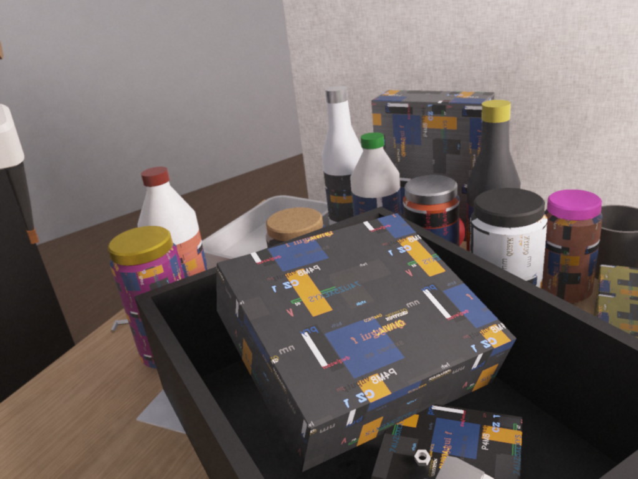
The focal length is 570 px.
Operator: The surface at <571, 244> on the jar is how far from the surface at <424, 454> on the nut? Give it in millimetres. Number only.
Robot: 333
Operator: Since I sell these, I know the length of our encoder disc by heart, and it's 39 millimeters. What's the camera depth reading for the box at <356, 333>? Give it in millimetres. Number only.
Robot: 444
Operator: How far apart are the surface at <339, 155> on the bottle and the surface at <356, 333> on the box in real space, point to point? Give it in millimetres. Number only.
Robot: 399
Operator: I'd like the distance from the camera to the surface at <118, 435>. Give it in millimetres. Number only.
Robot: 564
